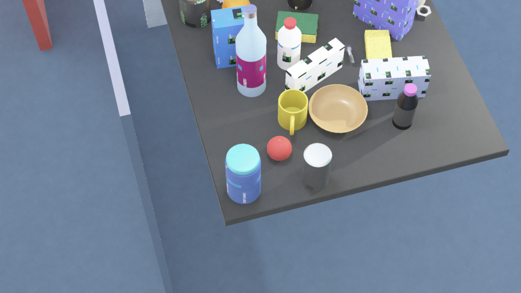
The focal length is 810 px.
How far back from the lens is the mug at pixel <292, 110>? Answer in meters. It's roughly 2.11 meters from the lens.
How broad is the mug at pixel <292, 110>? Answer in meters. 0.07 meters
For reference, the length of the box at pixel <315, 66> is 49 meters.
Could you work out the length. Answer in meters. About 0.18 meters, going by the photo. Is 49 meters a typo?
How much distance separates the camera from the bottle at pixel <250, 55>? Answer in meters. Close to 1.99 meters.
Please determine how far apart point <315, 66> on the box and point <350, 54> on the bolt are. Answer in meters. Somewhere around 0.16 meters.
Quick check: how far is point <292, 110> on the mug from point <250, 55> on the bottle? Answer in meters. Close to 0.2 meters.
